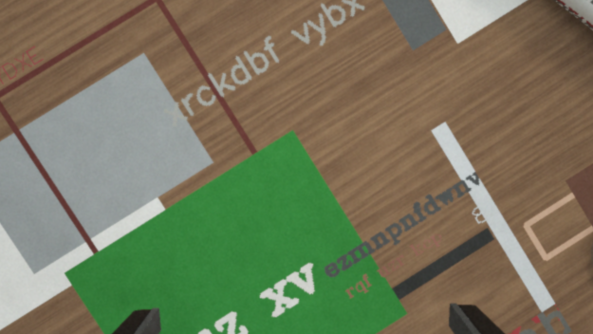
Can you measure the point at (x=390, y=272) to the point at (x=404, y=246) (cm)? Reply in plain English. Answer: They're about 0.9 cm apart.
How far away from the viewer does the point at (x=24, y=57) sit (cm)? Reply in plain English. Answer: Roughly 10.3 cm.
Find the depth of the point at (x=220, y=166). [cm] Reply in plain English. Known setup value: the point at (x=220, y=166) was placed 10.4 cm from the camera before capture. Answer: You said it's 10.4 cm.
